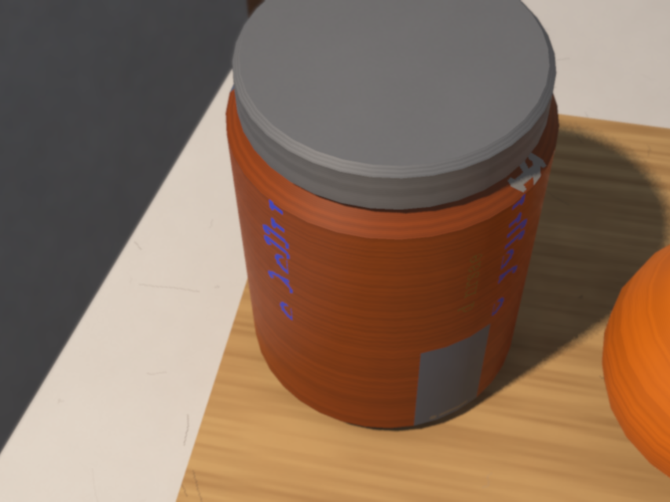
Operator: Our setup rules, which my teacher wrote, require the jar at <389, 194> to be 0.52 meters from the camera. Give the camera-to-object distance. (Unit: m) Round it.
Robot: 0.23 meters or so.
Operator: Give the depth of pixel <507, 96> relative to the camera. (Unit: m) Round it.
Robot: It's 0.24 meters away.
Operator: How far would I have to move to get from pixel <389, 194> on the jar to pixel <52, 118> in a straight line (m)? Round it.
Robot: ~0.45 meters
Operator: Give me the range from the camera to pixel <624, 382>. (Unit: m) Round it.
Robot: About 0.28 meters.
